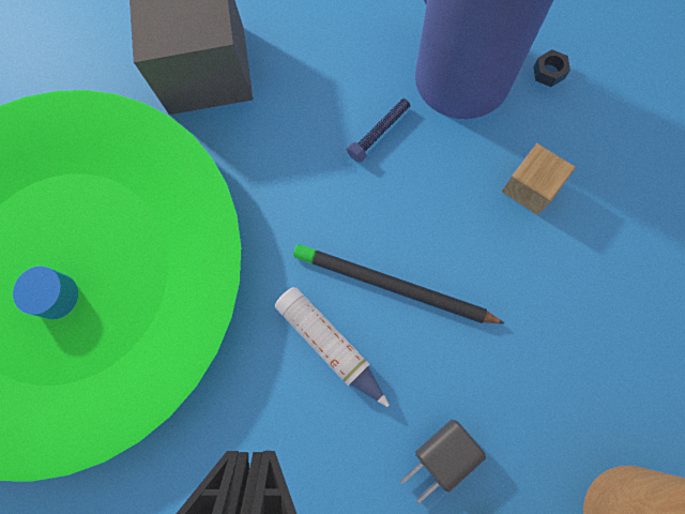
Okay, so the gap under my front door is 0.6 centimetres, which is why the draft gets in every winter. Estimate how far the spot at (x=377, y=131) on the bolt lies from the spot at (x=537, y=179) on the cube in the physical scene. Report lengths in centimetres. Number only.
10.3

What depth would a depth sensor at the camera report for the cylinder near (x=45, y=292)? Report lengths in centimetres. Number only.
30.9

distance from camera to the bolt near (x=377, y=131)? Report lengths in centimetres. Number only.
34.5

